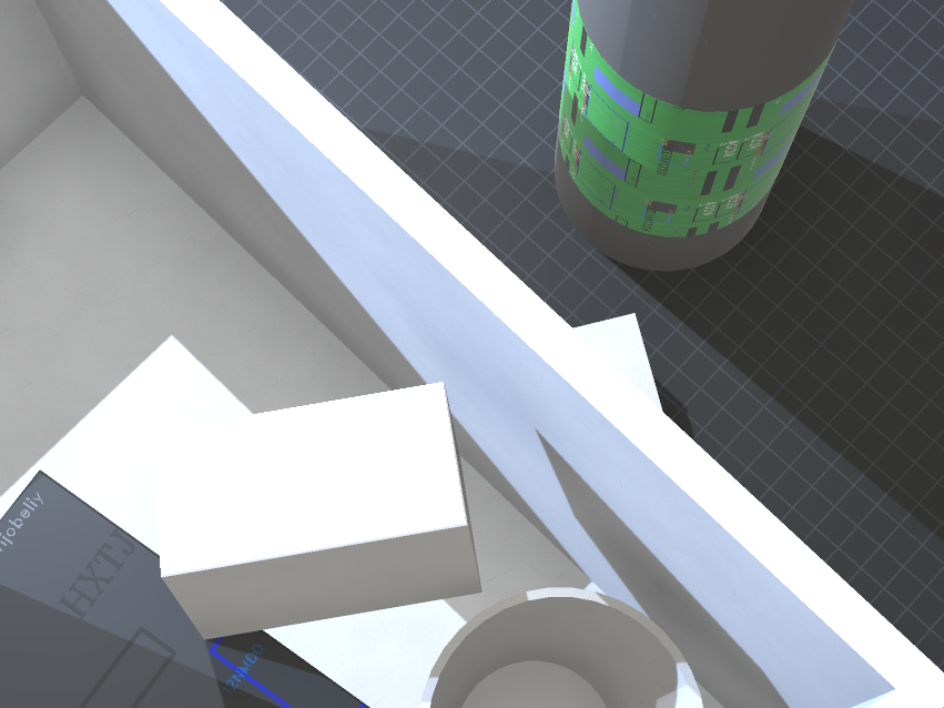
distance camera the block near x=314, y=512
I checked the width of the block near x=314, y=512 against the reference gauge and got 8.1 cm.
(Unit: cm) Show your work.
True size ≈ 8.1 cm (from the question)
Edge pixels: (159, 538), (464, 486)
Apparent size = sqrt((464 - 159)^2 + (538 - 486)^2) = 309 px
Focal length ≈ 1770 px
Distance from the camera = focal length * true size / apparent size = 1770 * 8.1 / 309 = 46.4 cm
